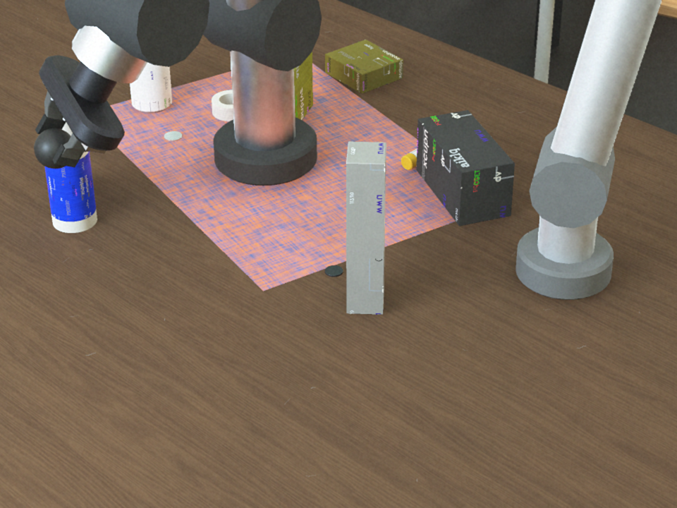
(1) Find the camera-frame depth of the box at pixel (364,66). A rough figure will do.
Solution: I'd say 1.9 m.
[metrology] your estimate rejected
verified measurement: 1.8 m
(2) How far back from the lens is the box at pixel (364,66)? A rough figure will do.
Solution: 1.8 m, as you mentioned.
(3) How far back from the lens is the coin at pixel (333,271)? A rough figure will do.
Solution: That's 1.5 m.
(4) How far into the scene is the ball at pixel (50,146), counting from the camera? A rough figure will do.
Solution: It's 1.4 m away.
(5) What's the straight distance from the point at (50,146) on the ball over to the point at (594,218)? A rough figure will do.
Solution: It comes to 0.5 m.
